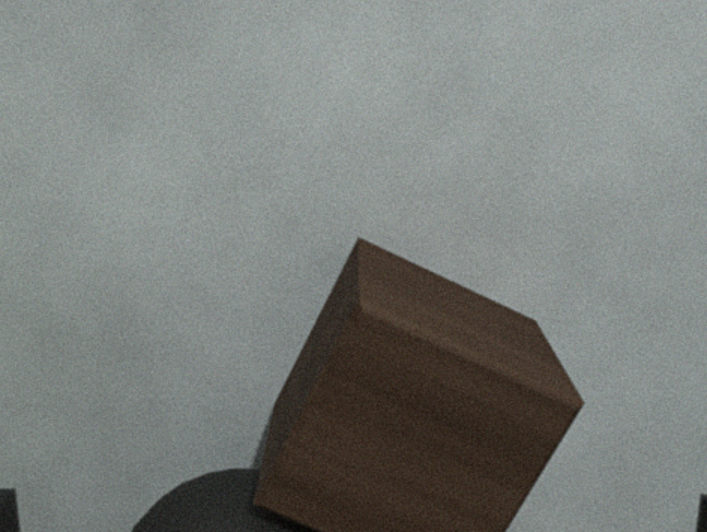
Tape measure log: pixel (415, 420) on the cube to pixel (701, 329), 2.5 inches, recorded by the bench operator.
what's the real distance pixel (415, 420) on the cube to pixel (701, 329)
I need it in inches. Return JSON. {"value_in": 2.5}
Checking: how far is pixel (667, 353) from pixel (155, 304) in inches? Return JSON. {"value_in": 3.6}
